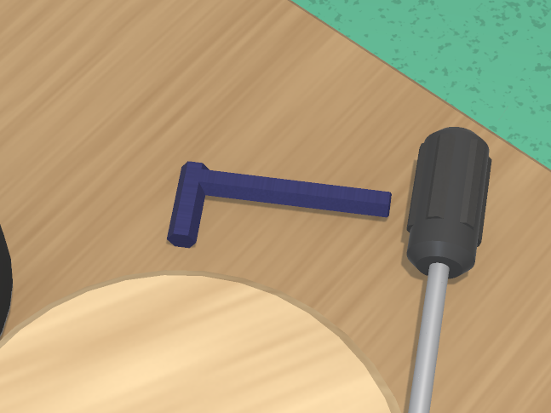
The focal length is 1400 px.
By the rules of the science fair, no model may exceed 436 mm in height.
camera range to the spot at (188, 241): 390 mm
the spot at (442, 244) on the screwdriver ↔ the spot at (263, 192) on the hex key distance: 55 mm
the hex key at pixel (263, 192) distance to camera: 395 mm
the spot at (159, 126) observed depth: 414 mm
